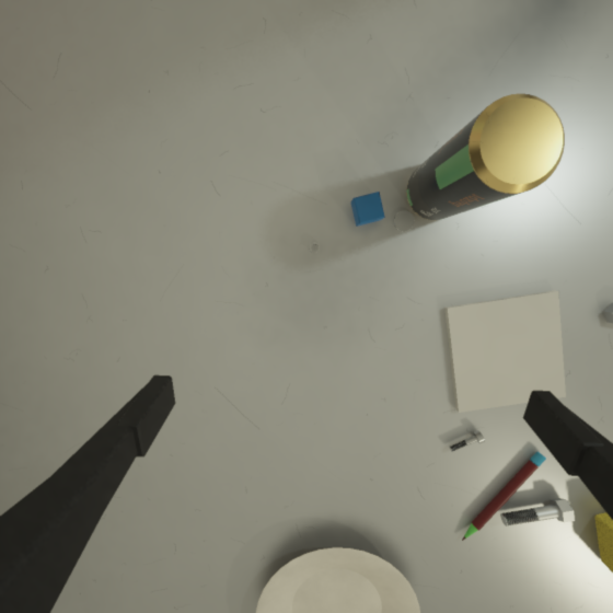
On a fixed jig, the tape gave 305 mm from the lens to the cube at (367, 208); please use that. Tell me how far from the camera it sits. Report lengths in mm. 305 mm
